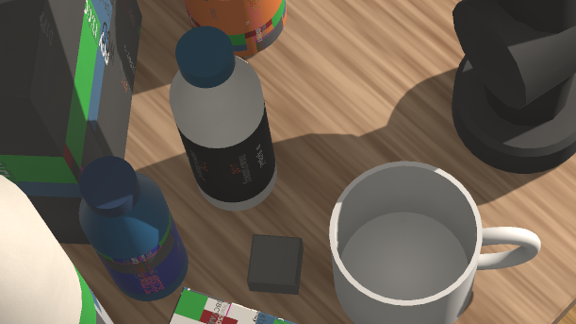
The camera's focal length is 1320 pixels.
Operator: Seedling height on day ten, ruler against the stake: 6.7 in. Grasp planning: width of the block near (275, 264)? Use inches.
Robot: My estimate is 1.2 in.
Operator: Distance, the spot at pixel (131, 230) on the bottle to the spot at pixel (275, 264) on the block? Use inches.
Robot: That's roughly 4.4 in.
